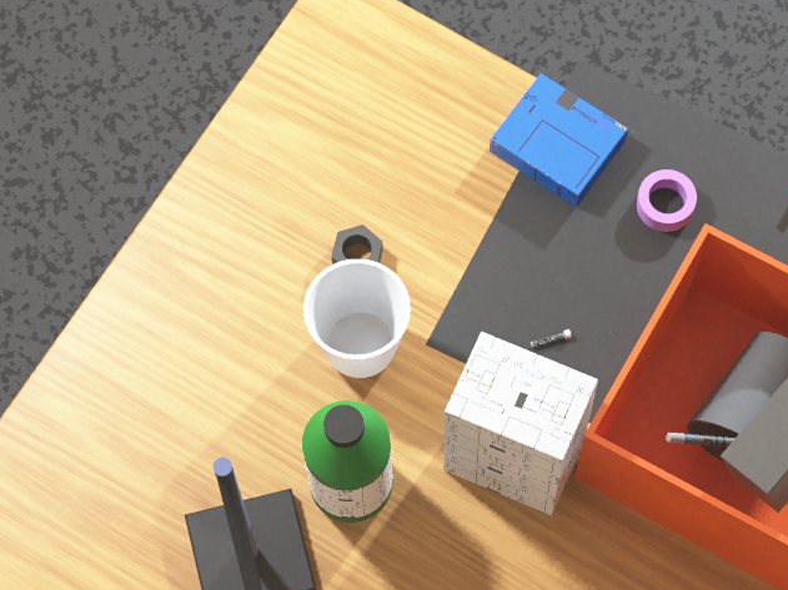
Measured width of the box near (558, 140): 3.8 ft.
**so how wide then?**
It looks closer to 0.3 ft, so I'd double-check that 3.8 ft.

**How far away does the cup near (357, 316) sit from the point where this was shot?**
6 ft

